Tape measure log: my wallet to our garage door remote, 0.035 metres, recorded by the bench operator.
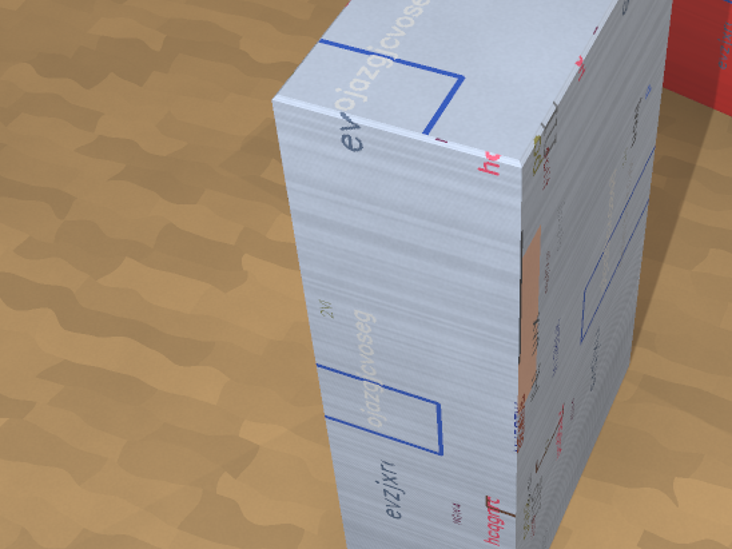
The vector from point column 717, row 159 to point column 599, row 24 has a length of 0.221 metres.
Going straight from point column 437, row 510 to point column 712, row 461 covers 0.098 metres.
